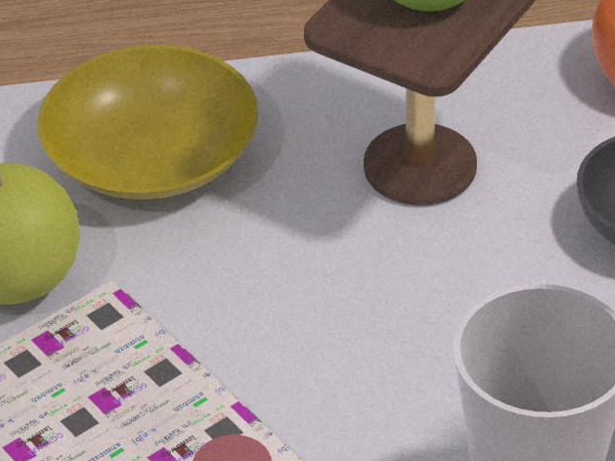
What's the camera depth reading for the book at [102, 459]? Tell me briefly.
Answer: Its depth is about 110.4 centimetres.
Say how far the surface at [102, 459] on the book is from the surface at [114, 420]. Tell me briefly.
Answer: Roughly 2.5 centimetres.
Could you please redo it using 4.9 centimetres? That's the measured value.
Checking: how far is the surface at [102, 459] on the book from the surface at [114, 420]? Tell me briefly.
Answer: Straight line: 4.9 centimetres.
